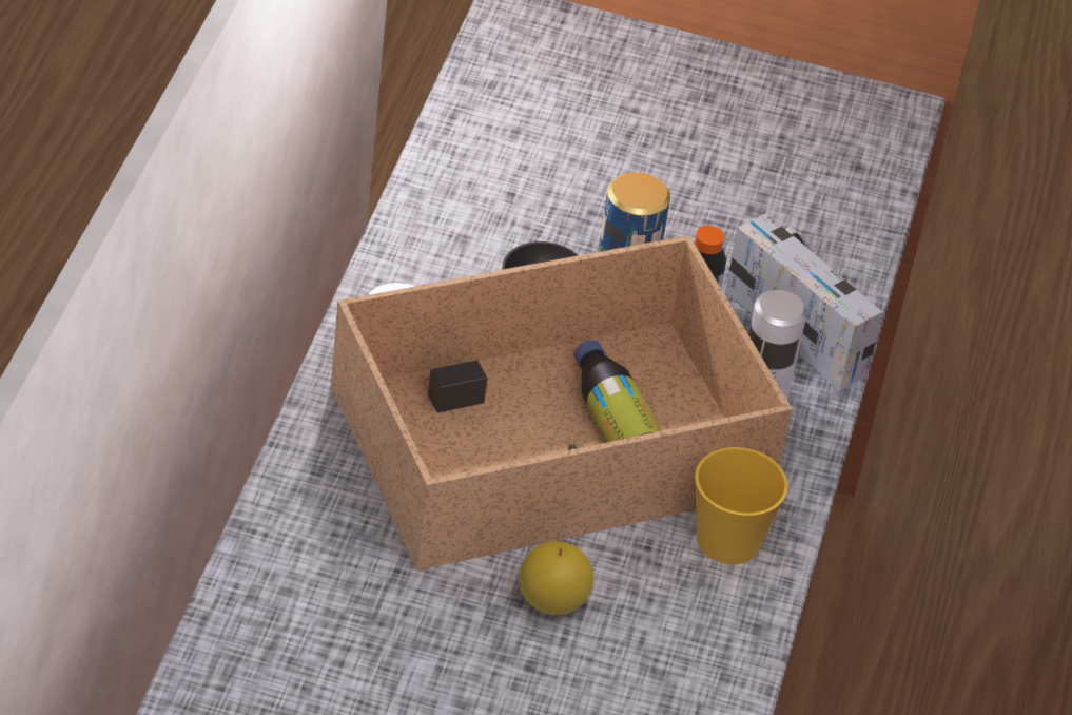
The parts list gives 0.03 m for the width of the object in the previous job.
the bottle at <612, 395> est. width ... 0.05 m
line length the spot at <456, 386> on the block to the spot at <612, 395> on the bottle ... 0.16 m
